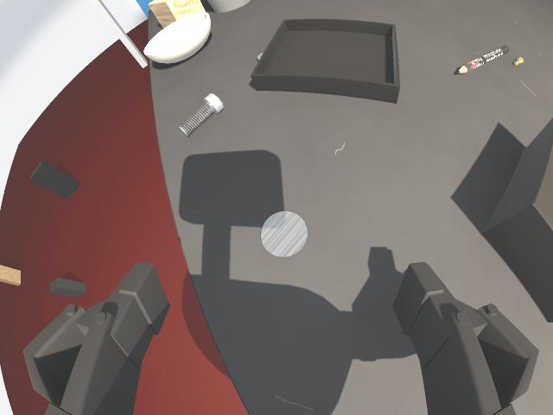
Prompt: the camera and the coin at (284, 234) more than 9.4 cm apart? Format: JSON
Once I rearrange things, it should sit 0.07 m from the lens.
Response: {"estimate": true}

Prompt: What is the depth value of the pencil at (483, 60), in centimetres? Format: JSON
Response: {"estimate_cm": 12.9}

